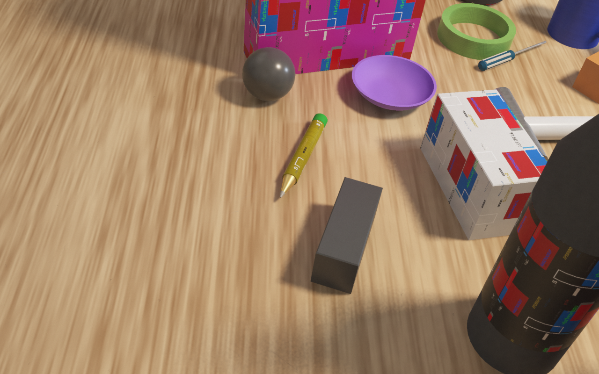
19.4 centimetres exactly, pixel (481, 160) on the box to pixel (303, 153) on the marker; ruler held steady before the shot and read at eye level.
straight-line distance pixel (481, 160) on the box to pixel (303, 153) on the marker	19.4 centimetres
